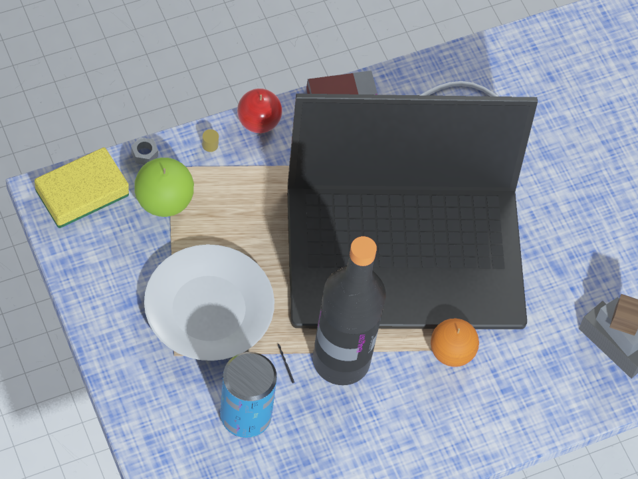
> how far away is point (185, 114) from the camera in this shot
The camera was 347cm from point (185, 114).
347cm
